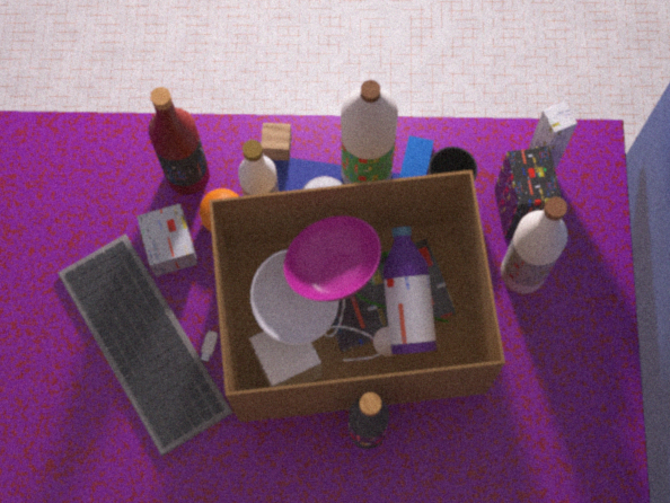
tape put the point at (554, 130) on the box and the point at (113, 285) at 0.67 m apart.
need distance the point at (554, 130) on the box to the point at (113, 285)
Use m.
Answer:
0.67 m
